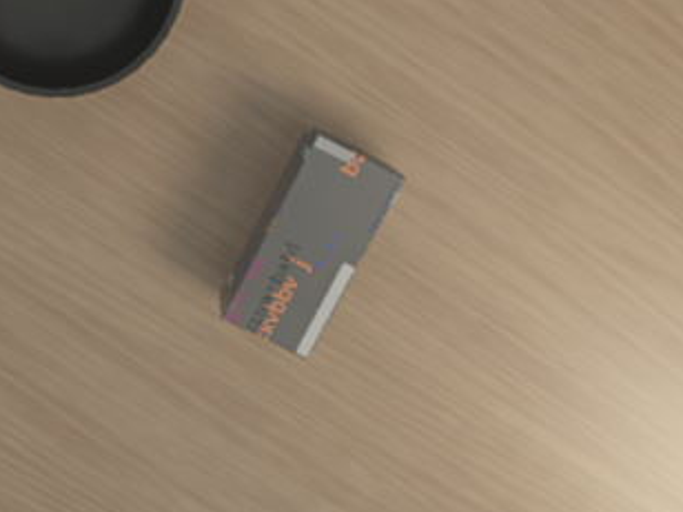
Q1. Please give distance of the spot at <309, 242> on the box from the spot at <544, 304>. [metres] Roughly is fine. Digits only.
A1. 0.11

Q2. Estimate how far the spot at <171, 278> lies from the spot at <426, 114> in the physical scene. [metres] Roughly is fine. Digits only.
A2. 0.12

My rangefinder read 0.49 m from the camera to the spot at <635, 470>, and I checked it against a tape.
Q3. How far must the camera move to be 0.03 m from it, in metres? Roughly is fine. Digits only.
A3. 0.46

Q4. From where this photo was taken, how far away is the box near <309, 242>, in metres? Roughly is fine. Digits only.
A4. 0.42

